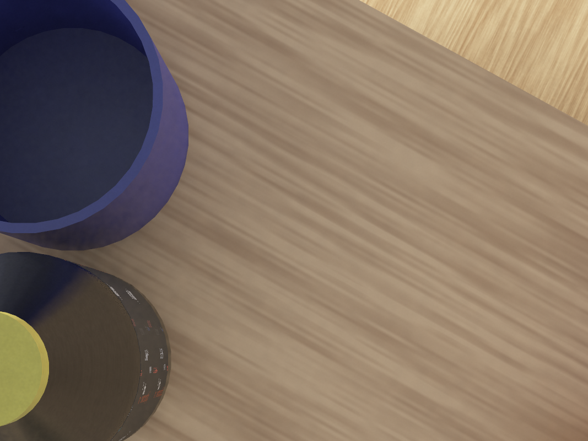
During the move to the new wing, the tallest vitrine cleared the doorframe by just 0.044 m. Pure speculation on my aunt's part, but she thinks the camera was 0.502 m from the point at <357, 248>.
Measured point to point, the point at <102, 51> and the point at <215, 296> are 0.096 m apart.
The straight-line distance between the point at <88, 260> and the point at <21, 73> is 0.071 m.
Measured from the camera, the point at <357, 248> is 0.686 m away.
